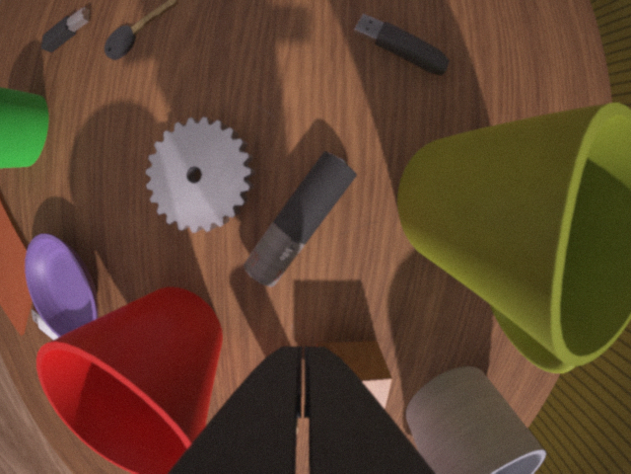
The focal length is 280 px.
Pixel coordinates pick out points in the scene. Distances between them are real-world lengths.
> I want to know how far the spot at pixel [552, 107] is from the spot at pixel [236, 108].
201 millimeters.
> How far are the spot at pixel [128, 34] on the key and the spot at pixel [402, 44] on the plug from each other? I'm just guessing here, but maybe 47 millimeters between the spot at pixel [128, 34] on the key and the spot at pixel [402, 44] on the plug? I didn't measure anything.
154 millimeters.
